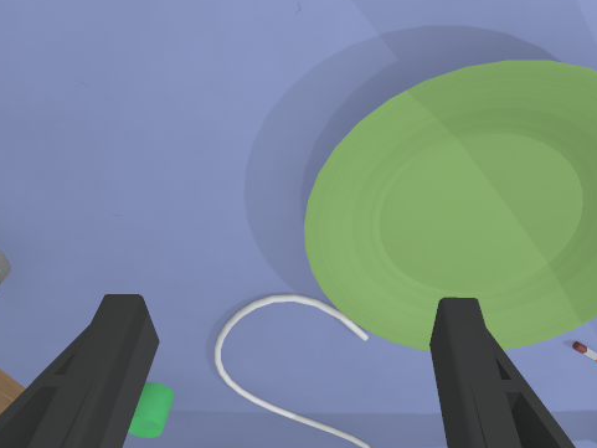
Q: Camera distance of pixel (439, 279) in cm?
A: Around 34.1 cm
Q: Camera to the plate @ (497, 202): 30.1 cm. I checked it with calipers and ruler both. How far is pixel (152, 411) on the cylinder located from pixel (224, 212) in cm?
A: Around 23.2 cm
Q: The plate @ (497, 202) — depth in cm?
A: 30.1 cm
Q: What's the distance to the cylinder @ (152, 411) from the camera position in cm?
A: Around 45 cm
